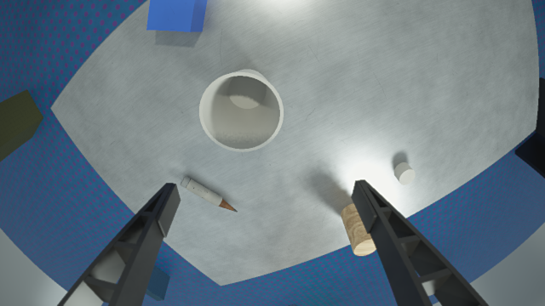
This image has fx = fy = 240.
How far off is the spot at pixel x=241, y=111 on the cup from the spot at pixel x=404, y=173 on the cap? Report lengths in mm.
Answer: Around 259 mm.
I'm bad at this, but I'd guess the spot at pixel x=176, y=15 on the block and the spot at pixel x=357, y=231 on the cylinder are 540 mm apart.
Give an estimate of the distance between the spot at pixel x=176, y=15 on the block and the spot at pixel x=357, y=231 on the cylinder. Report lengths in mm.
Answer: Approximately 360 mm.
